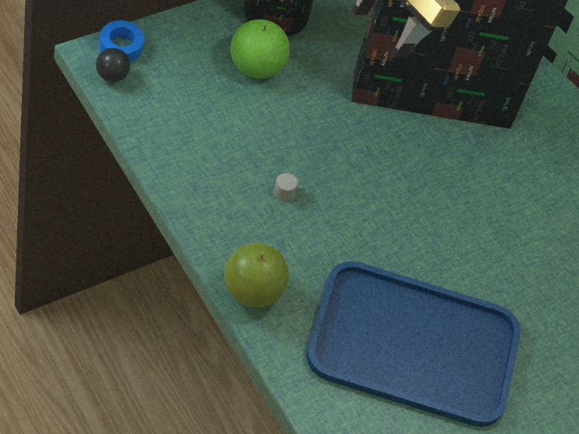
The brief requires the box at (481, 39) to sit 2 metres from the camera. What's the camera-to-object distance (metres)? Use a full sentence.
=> The z-distance from the camera to the box at (481, 39) is 1.88 metres.
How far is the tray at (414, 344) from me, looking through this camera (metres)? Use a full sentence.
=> The distance between the lens and the tray at (414, 344) is 1.8 metres.
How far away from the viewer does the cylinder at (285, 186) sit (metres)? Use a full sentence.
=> The depth of the cylinder at (285, 186) is 1.87 metres.
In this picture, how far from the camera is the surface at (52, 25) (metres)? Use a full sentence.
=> The distance from the camera to the surface at (52, 25) is 2.02 metres.
